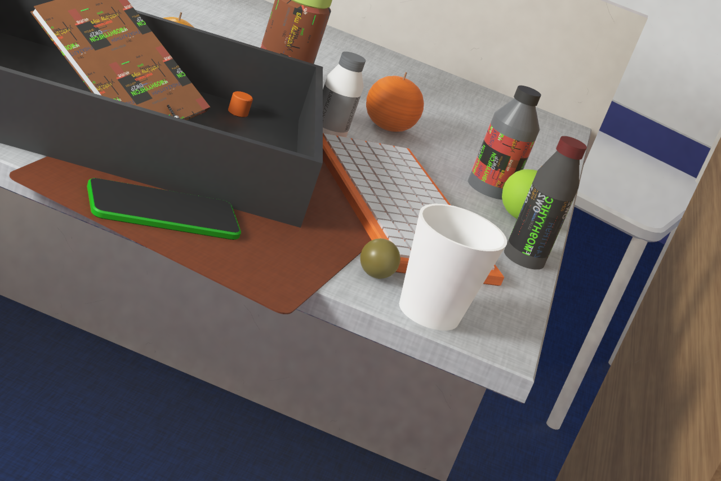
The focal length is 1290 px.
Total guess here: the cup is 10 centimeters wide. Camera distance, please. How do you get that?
True span: about 7.4 cm
Opposite edges: (412, 247), (480, 288)
Span in pixels = sqrt((480 - 412)^2 + (288 - 247)^2) = 79 px
Distance = focal length * true span / span in pixels = 1290 * 7.4 / 79 = 120.8 cm
